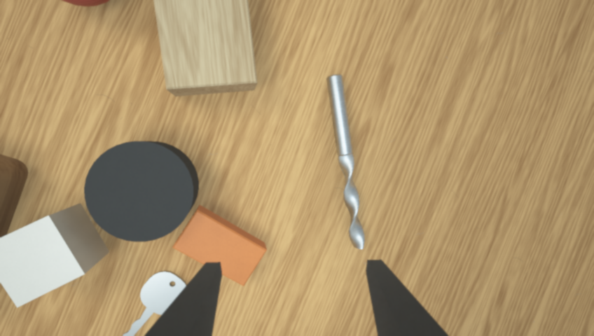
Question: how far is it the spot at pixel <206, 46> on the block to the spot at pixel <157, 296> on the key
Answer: Estimated: 16.3 centimeters.

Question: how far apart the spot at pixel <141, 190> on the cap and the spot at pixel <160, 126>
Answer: 4.8 centimeters

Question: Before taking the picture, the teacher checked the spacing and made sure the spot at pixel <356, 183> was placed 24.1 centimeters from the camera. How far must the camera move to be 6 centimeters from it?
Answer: Going by the figure you gave, it's 18.1 centimeters.

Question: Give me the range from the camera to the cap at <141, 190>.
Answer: 18.4 centimeters from the camera.

